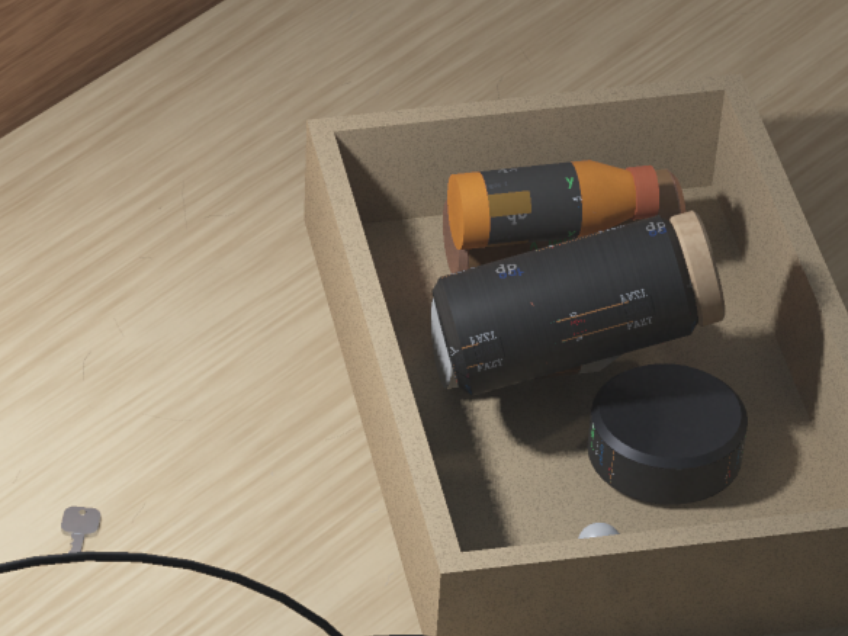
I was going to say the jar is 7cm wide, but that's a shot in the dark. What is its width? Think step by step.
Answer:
Distance from the camera ≈ 188.5 cm
Edge pixels: (563, 243), (596, 360)
Apparent size = sqrt((596 - 563)^2 + (360 - 243)^2) = 122 px
Focal length ≈ 3490 px
Actual size = distance from the camera * apparent size / focal length = 188.5 * 122 / 3490 = 6.6 cm
